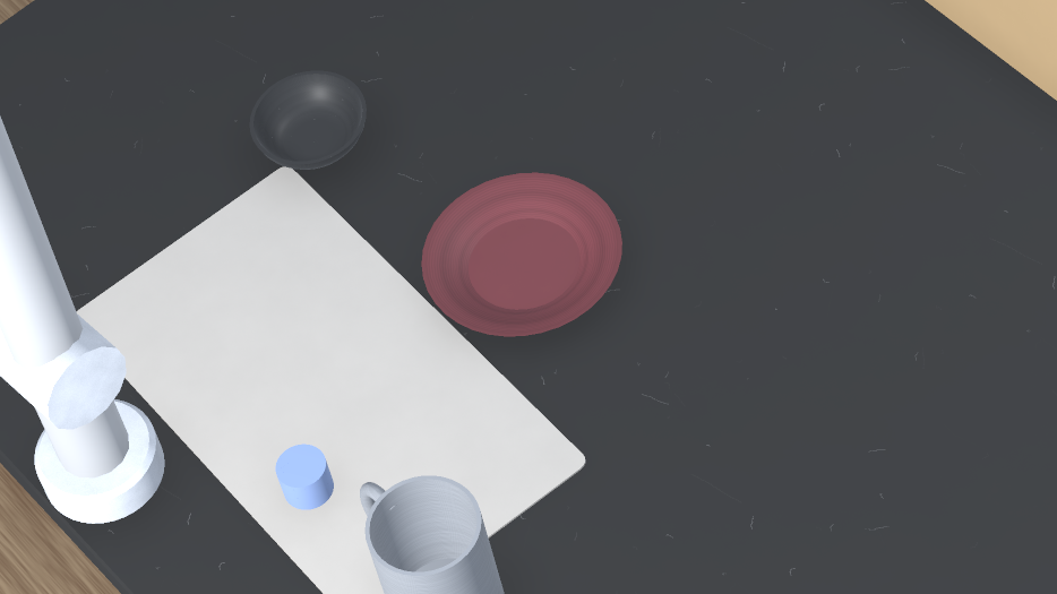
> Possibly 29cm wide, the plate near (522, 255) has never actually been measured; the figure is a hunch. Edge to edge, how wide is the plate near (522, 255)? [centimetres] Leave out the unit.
14
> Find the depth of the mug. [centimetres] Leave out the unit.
241
